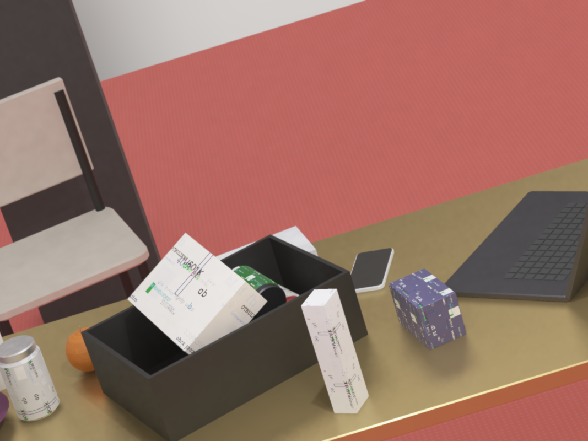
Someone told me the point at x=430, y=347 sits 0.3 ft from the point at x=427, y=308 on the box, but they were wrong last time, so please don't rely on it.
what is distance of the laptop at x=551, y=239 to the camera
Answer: 9.5 ft.
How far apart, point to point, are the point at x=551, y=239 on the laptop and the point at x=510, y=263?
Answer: 0.3 ft.
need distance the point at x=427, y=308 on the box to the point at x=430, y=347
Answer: 0.2 ft.
